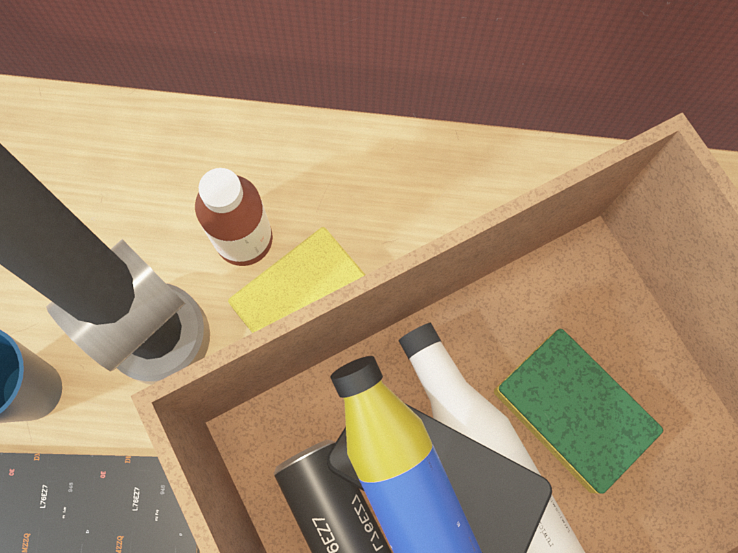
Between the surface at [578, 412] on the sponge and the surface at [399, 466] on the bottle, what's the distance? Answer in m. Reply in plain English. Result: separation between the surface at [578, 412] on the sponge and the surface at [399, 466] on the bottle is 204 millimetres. You said it's 0.204 m.
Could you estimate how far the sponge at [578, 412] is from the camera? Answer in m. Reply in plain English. The camera is 0.591 m from the sponge at [578, 412].
